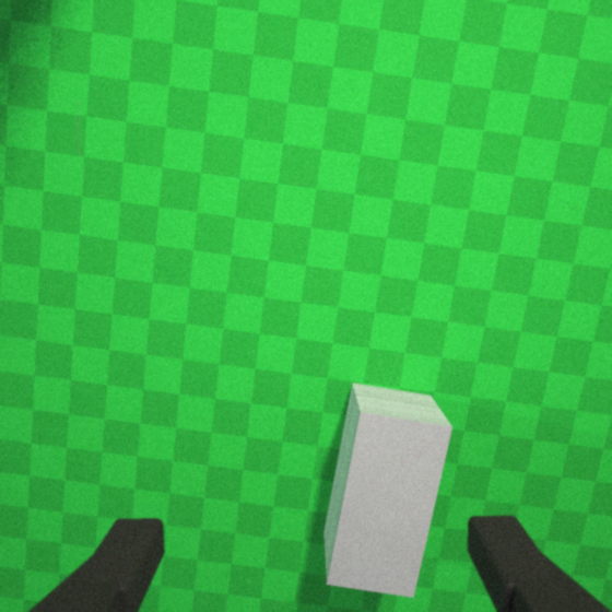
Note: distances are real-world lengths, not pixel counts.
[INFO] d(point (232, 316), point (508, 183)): 4.6 in.
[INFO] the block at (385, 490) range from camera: 7.1 in.
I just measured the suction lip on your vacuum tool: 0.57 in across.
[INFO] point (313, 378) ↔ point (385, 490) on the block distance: 2 in.
